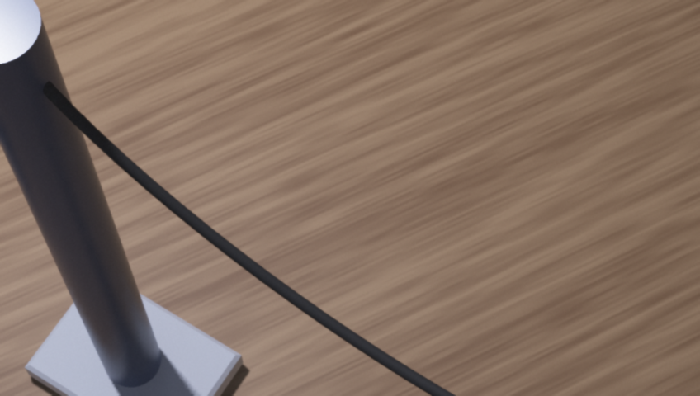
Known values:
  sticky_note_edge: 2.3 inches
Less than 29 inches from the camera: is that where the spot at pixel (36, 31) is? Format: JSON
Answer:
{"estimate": true}
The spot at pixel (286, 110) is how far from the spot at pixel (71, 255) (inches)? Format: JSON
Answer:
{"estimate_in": 9.6}
